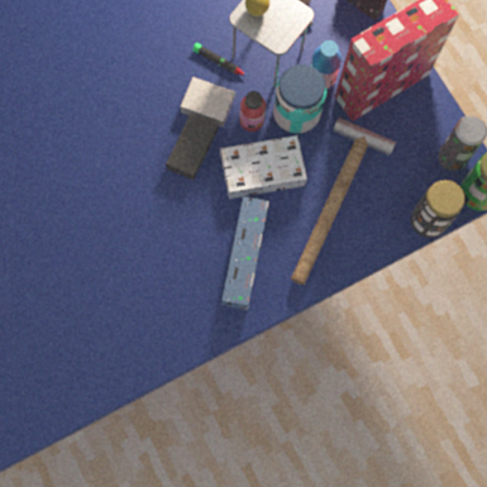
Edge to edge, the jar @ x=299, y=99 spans 0.3 ft.
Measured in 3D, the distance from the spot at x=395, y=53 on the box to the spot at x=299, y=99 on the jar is 0.6 ft.
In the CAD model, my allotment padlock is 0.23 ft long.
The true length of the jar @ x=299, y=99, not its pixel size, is 0.4 ft.
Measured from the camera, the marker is 5.5 ft away.
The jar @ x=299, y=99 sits 5.1 ft from the camera.
